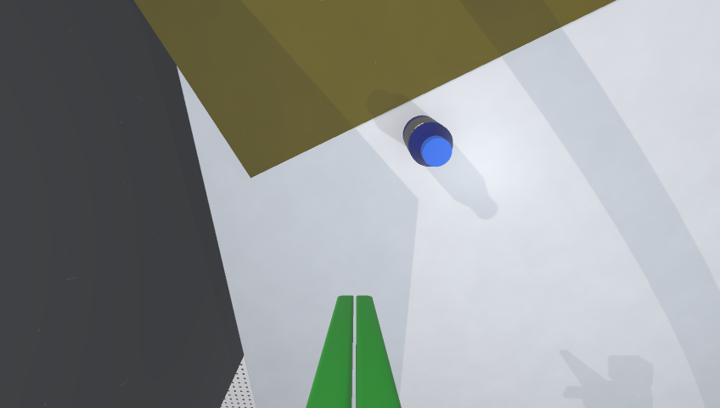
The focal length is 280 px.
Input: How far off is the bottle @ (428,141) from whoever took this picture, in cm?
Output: 28.8 cm
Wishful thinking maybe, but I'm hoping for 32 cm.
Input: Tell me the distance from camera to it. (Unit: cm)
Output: 28.8 cm
